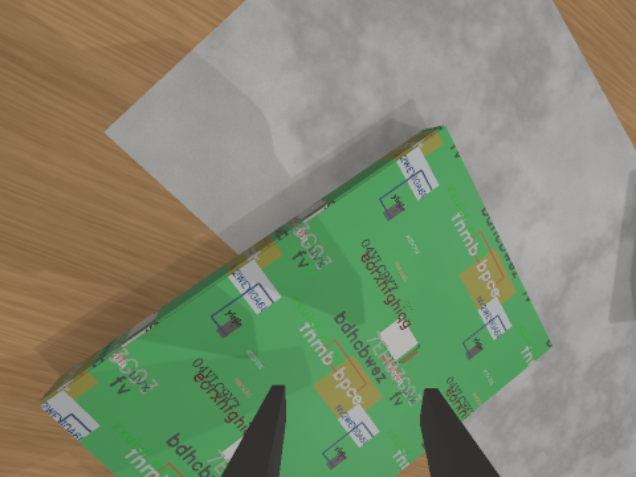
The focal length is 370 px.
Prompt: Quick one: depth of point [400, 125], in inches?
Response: Roughly 7.4 inches.

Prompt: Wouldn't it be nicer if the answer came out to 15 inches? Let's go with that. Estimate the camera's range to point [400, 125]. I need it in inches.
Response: I'd estimate 7.4 inches.

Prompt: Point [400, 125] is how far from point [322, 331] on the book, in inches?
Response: Around 4.3 inches, point to point.

